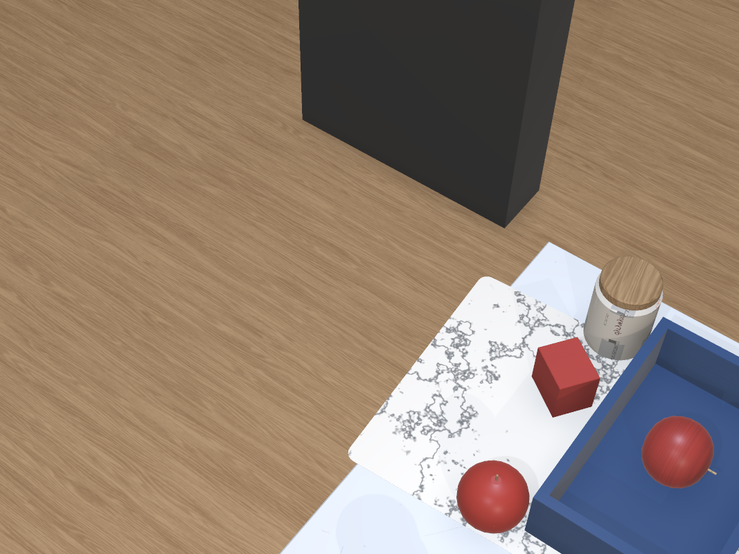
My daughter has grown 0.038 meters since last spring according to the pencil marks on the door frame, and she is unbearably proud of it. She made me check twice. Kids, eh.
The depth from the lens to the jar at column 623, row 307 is 1.4 meters.
